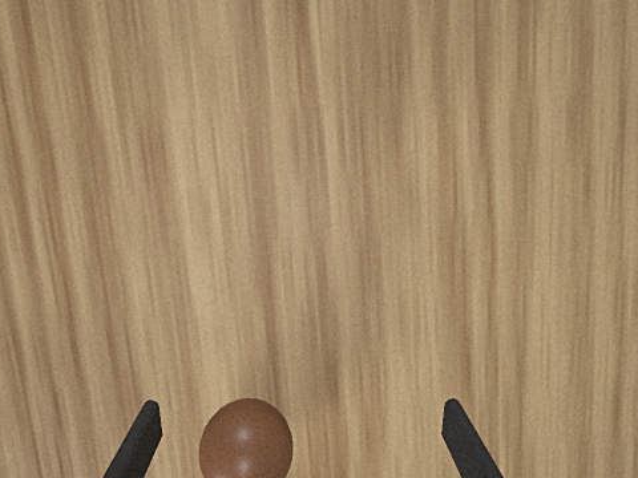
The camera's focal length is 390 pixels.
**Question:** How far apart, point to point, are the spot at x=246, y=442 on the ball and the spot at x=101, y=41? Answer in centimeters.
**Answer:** 17 cm

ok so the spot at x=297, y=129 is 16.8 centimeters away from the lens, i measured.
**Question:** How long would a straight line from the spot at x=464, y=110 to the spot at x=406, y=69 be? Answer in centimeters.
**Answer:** 3.1 cm

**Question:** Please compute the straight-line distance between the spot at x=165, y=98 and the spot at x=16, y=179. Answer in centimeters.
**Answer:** 7.3 cm

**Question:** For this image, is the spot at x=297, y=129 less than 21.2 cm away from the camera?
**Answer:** Yes

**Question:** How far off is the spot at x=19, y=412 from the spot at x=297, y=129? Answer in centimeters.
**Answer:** 18.2 cm

